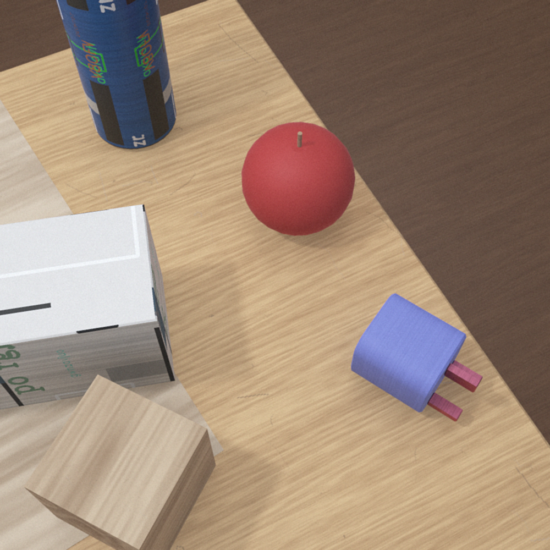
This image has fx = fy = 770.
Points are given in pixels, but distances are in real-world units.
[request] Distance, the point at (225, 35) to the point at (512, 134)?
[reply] 1201 millimetres or so.
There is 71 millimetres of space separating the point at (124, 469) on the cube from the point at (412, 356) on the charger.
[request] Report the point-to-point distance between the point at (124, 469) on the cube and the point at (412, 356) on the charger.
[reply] It's 71 millimetres, as stated.
